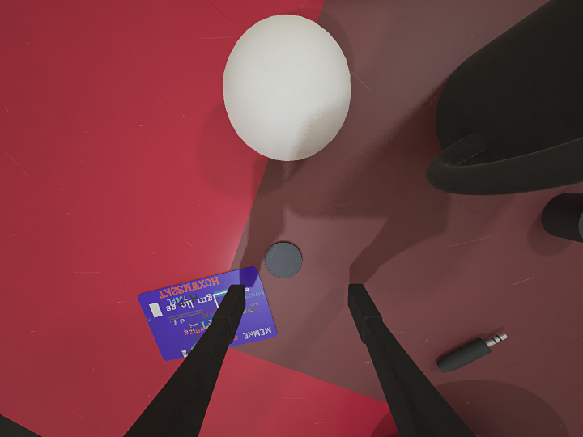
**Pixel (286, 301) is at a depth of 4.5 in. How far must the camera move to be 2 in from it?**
2.5 in

